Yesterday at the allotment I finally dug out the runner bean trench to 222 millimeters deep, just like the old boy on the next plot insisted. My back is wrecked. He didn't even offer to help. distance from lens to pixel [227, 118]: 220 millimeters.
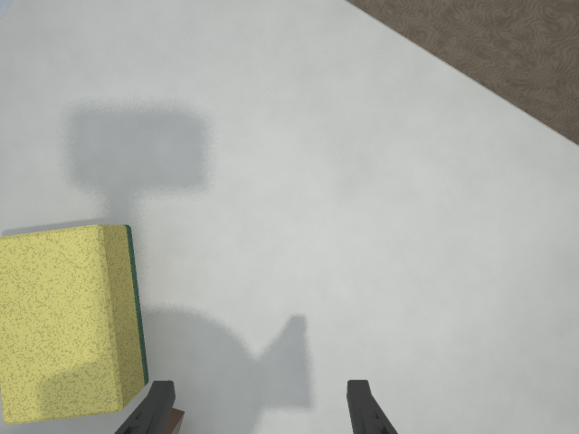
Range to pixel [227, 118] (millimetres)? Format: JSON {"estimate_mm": 220}
